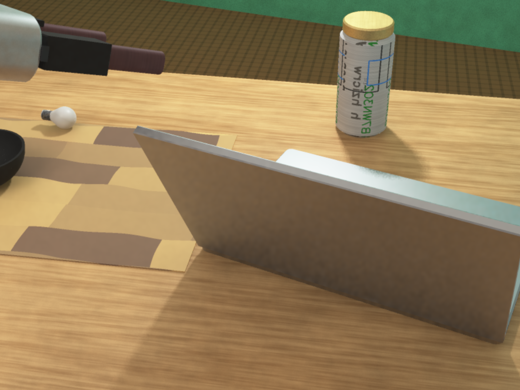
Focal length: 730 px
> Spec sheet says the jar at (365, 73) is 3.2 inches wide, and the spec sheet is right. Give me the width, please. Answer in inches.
3.2
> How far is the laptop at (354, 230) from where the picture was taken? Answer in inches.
28.2
